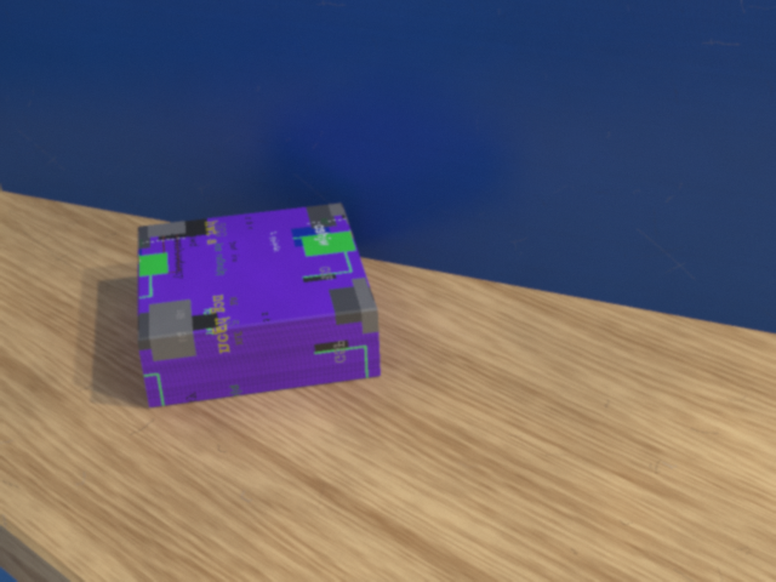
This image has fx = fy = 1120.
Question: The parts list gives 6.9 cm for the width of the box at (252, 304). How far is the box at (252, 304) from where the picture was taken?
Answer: ~33.2 cm.

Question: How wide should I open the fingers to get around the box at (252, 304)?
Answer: 6.9 cm.

